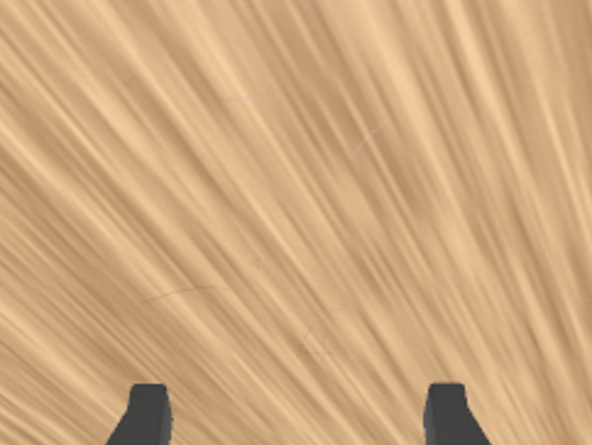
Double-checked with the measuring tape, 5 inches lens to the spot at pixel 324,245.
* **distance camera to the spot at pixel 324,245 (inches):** 5
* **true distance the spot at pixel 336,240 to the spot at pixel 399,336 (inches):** 1
